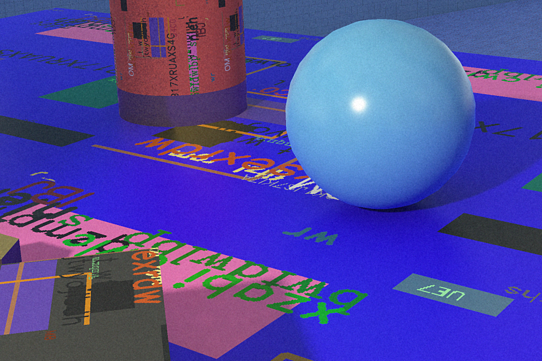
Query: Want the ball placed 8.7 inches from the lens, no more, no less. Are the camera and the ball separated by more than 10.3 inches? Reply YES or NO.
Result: YES
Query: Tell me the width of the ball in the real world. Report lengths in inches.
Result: Roughly 2.5 inches
